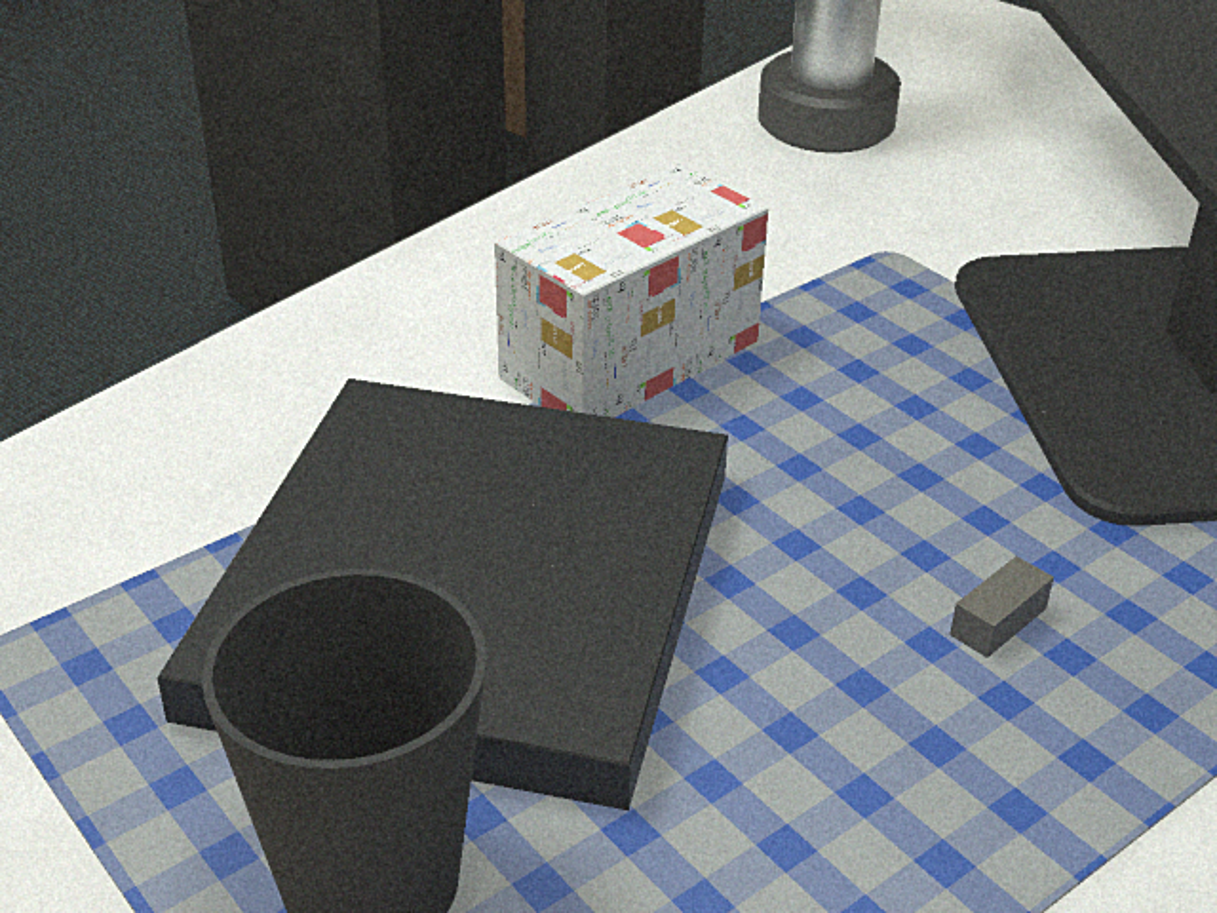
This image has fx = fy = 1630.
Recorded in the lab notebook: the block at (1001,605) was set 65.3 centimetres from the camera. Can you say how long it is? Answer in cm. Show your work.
Depth = 65.3 cm (given)
Edges: (960, 640), (1043, 570)
Size in the image = sqrt((1043 - 960)**2 + (640 - 570)**2) = 109 px
True size = depth * size in the image / focal length = 65.3 * 109 / 1630 = 4.4 cm
